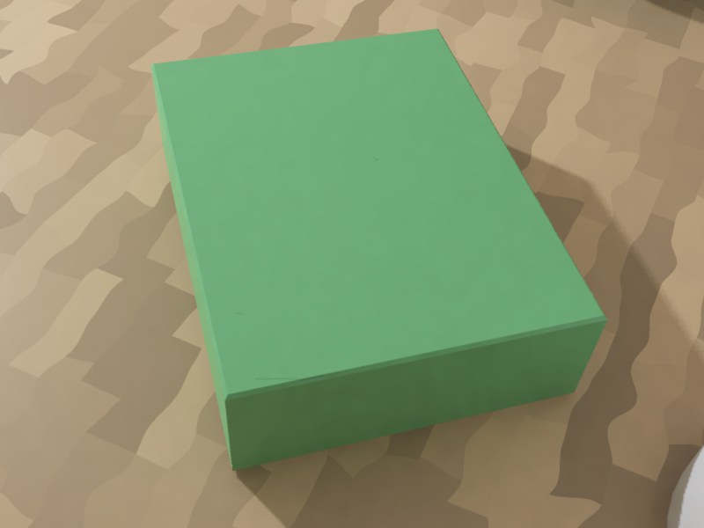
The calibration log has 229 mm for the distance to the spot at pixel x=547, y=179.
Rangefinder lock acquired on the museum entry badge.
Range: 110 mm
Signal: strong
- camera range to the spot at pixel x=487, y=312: 164 mm.
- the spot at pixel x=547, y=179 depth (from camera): 229 mm.
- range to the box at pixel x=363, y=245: 174 mm.
